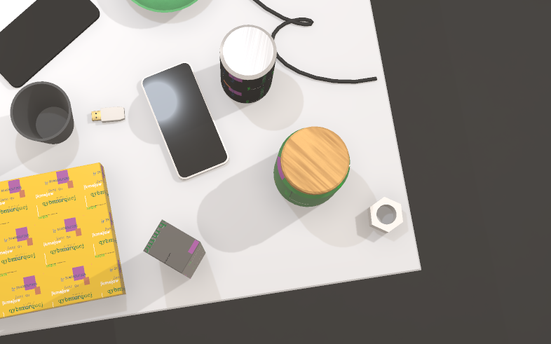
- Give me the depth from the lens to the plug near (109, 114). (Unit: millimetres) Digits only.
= 1043
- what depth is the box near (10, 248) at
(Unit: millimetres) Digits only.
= 985
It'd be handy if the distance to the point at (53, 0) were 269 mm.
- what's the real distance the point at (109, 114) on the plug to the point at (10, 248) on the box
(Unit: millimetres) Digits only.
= 208
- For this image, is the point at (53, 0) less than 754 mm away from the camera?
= nope
